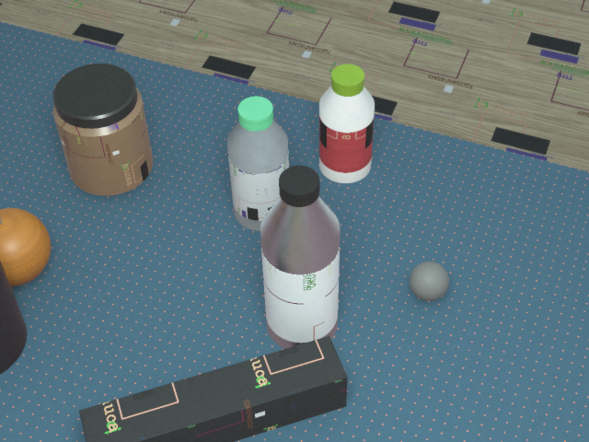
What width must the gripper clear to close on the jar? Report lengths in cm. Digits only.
8
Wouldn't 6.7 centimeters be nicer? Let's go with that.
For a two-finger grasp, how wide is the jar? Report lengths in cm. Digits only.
8
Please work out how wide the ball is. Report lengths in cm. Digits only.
3.3
